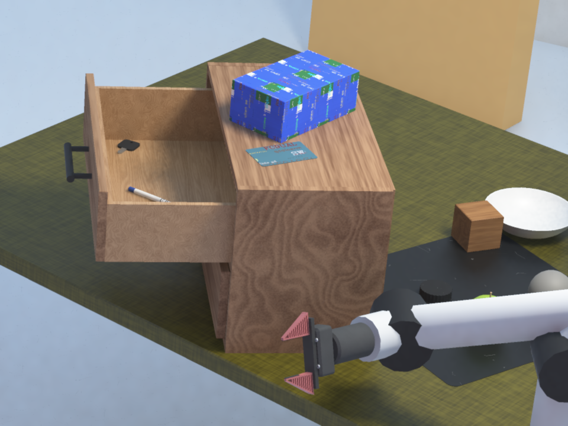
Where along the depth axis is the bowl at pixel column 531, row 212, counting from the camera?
~10.7ft.

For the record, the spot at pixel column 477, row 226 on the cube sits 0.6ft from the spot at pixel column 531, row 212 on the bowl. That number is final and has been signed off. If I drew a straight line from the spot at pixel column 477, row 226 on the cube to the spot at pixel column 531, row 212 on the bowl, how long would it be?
0.6ft.

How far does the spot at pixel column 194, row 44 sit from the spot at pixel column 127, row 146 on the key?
~8.2ft.

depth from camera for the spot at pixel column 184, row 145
~10.7ft.

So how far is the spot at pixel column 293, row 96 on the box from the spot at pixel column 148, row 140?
~1.2ft.

